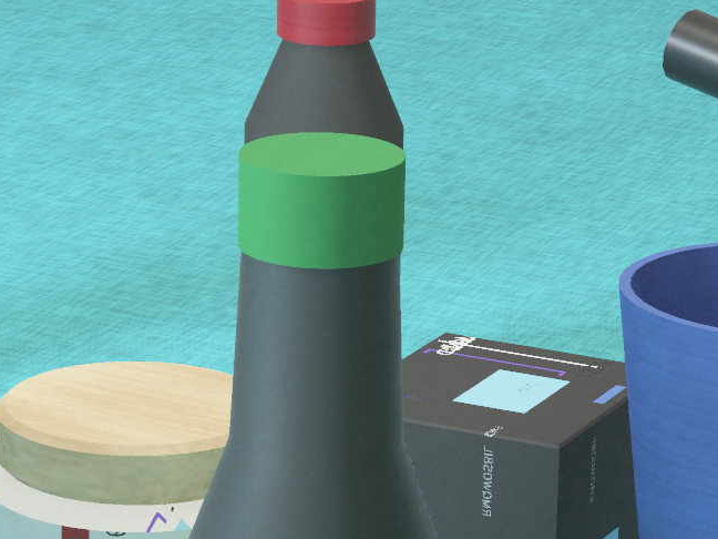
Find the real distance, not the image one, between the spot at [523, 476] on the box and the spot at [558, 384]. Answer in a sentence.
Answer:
It's about 5.1 cm.
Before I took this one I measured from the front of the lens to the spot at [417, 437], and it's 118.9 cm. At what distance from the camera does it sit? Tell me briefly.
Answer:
From what you told me, 118.9 cm.
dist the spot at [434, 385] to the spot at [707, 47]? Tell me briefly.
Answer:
Straight line: 13.1 cm.
